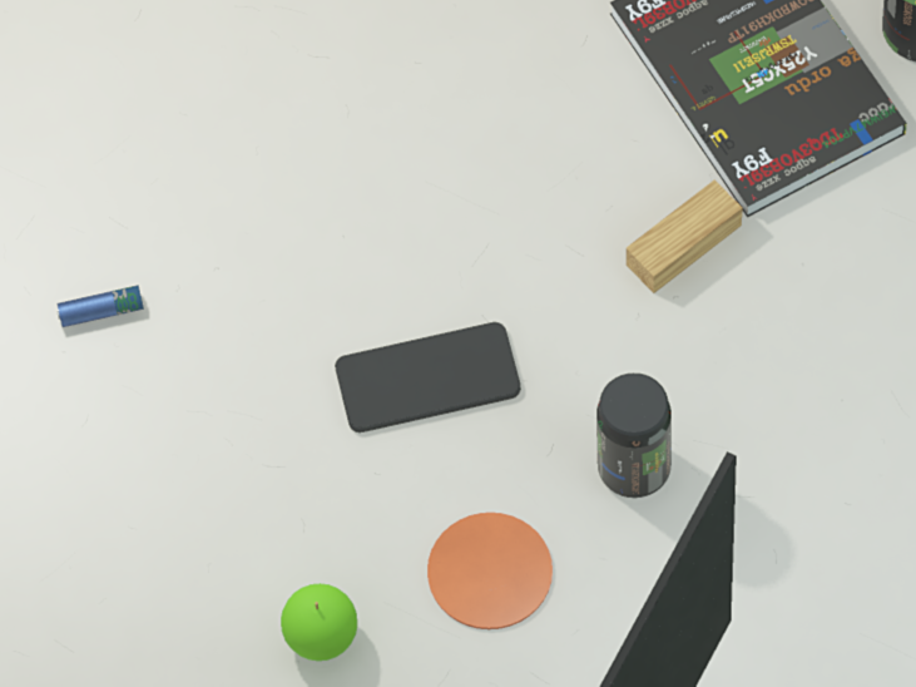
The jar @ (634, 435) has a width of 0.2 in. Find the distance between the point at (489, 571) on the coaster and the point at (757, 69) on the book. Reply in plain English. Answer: The distance is about 1.7 feet.
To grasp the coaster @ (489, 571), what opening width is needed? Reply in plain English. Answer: Around 0.3 feet across.
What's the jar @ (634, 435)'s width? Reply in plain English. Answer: Roughly 0.2 feet. The 0.2 in figure must have the wrong number or unit.
